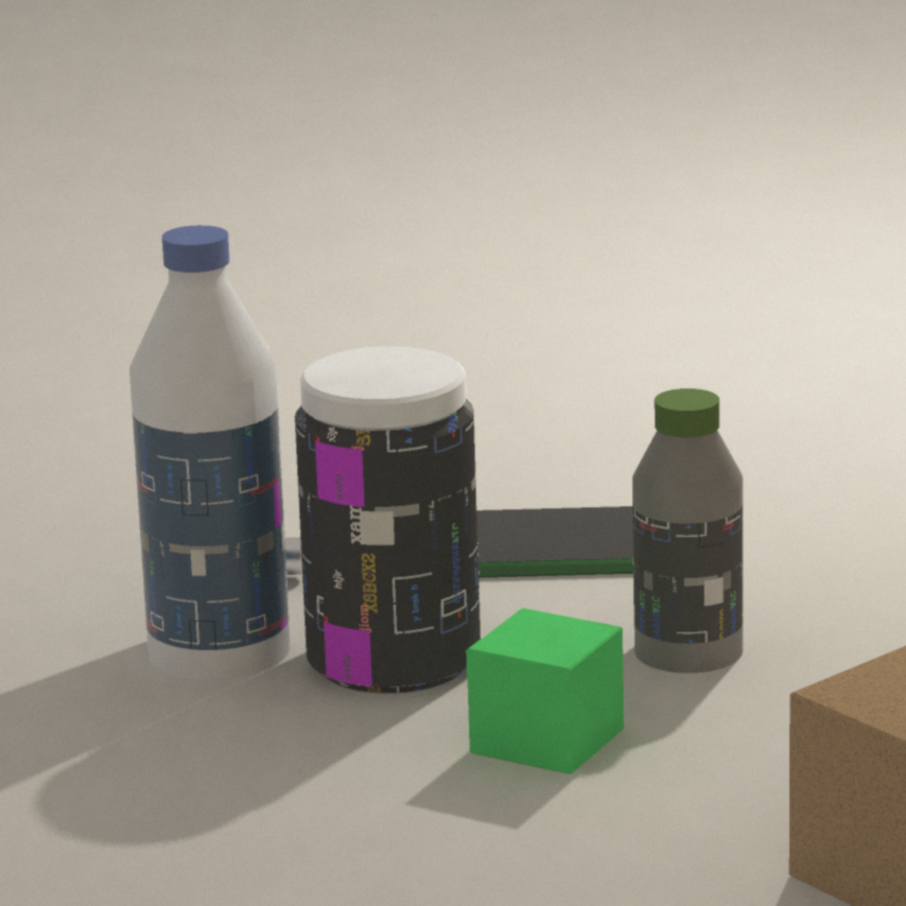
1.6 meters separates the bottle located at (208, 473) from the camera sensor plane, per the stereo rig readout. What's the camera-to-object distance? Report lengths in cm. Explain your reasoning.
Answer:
Distance ≈ 160.0 cm (from the question)
Answer: 160.0 cm
